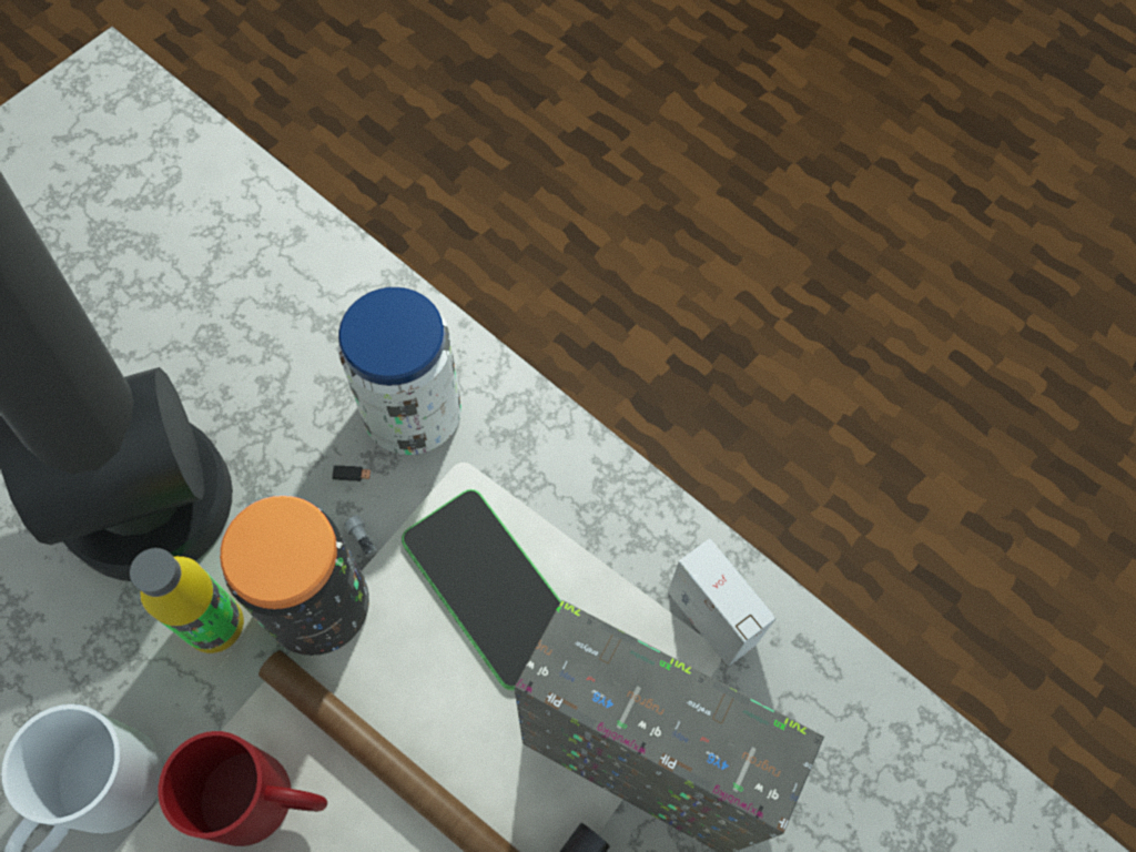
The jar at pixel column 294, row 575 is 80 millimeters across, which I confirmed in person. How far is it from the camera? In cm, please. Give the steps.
Actual span = 8.0 cm (given)
Edges: (254, 617), (338, 533)
Span in pixels = sqrt((338 - 254)^2 + (617 - 533)^2) = 119 px
Focal length ≈ 1110 px
Distance from the camera = focal length * actual span / span in pixels = 1110 * 8.0 / 119 = 74.6 cm
